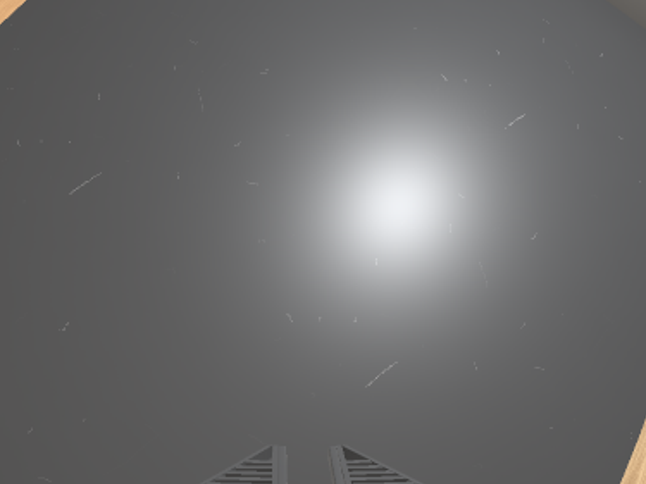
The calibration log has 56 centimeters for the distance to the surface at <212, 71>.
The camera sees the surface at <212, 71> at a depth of 56 centimeters.
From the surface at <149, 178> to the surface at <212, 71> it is 14.2 centimeters.
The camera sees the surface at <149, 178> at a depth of 50.6 centimeters.
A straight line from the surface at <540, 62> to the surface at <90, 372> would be 62.8 centimeters long.
